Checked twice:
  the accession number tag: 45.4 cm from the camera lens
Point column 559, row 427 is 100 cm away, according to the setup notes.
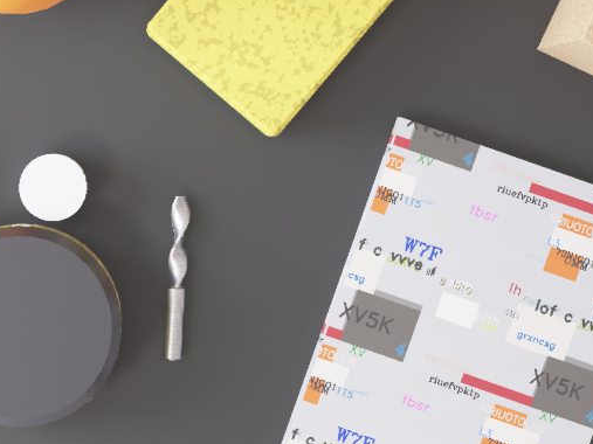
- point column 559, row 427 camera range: 100 cm
